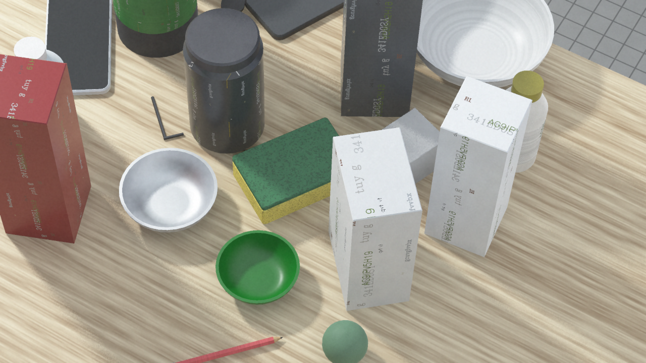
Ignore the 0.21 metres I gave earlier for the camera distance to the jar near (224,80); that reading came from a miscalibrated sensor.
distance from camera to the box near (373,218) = 1.27 metres
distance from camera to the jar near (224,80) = 1.4 metres
